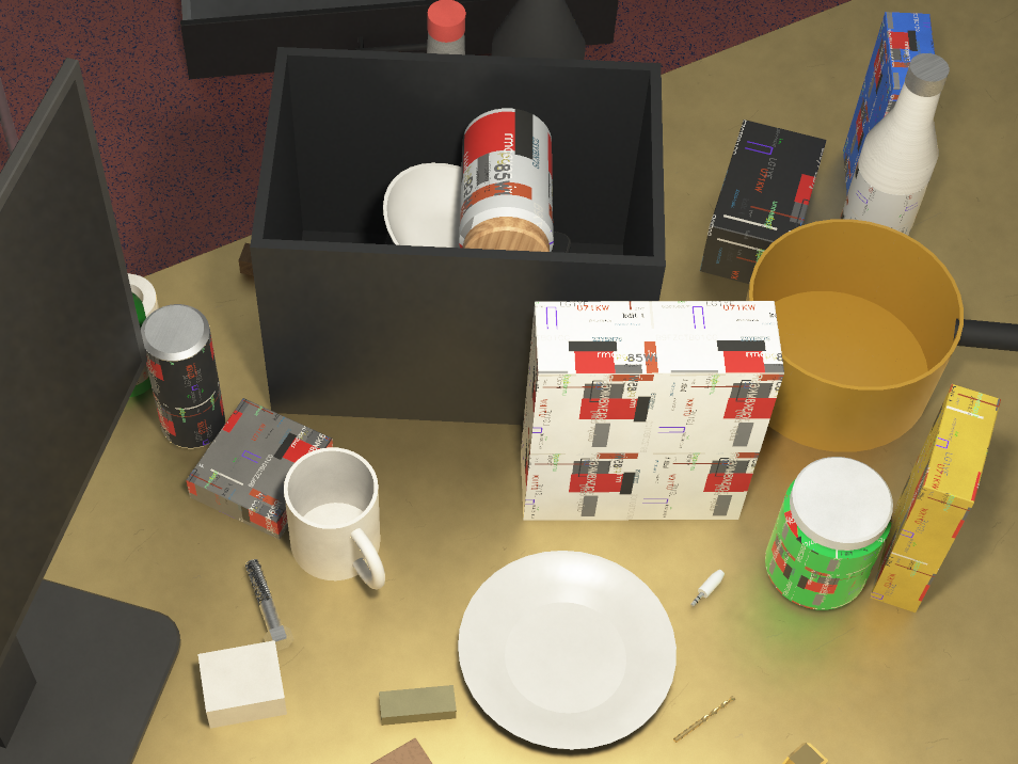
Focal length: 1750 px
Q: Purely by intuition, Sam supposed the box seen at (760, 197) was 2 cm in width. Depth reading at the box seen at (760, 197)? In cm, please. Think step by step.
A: True size ≈ 7.3 cm
Edge pixels: (721, 193), (804, 217)
Apparent size = sqrt((804 - 721)^2 + (217 - 193)^2) = 86 px
Distance = focal length * true size / apparent size = 1750 * 7.3 / 86 = 148.5 cm
